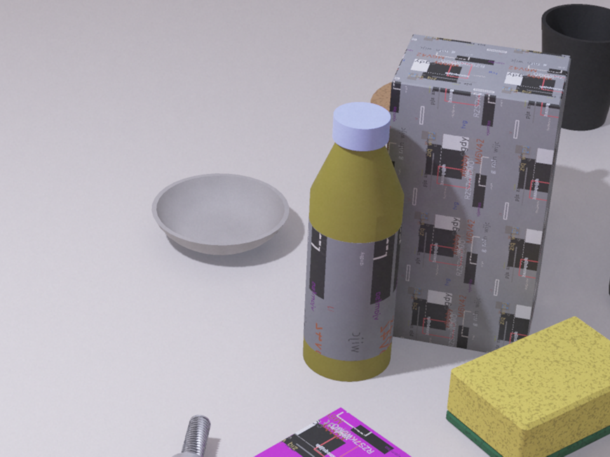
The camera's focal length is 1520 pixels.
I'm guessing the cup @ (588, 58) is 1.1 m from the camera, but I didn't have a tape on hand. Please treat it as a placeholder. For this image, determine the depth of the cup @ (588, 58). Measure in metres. 1.08 m.
